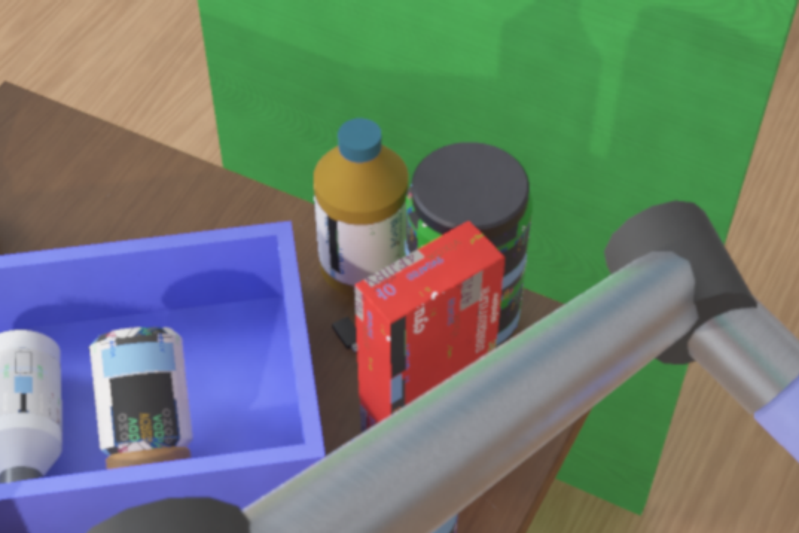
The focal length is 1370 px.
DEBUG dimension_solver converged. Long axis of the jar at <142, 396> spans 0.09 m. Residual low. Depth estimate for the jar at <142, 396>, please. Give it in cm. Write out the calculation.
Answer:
Real span ≈ 9.0 cm (your figure)
Opposite edges: (133, 328), (149, 464)
Span in pixels = √((149 - 133)² + (464 - 328)²) = 137 px
Distance from the camera = focal length · real span / span in pixels = 1370 · 9.0 / 137 = 90.0 cm
